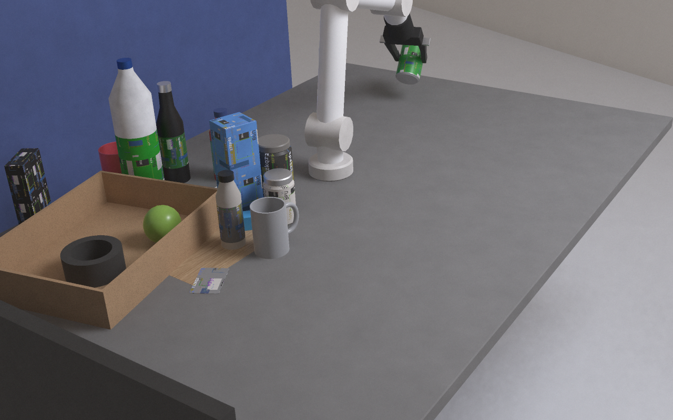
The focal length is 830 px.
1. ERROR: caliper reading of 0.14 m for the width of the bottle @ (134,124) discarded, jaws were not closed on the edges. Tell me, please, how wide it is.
Probably around 0.09 m.
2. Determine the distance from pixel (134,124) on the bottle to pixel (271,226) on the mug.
About 0.4 m apart.
